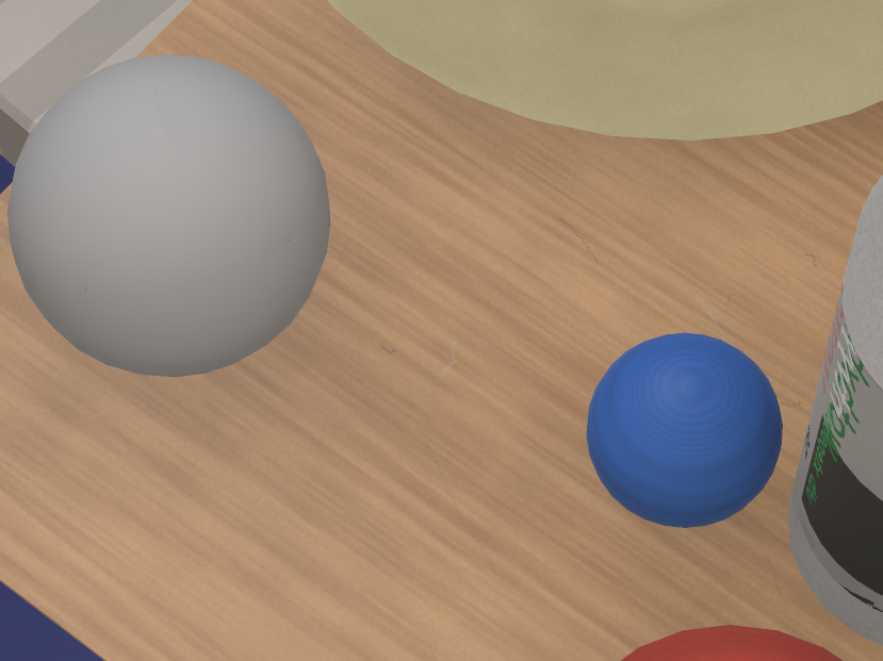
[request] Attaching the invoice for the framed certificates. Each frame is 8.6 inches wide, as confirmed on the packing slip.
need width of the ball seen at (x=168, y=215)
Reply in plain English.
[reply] My estimate is 2.6 inches.
